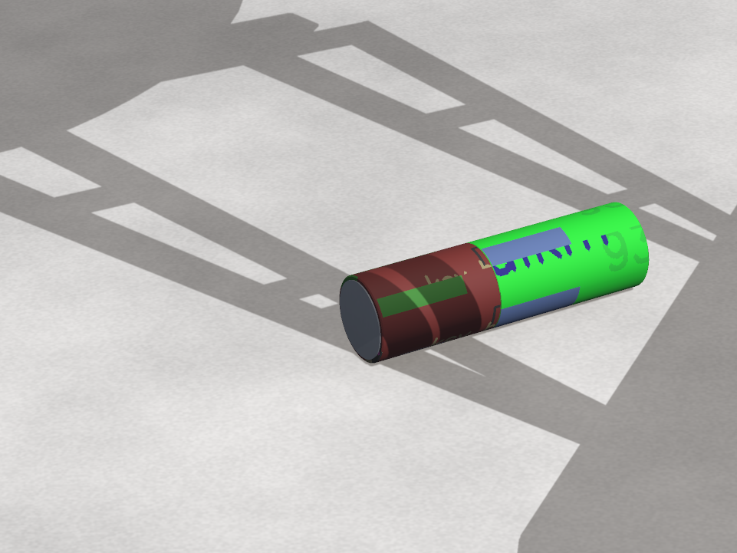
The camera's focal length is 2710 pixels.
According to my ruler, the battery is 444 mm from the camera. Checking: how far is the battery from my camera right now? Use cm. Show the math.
Distance = 44.4 cm (given)
There's nothing to calculate: the depth is 44.4 cm.
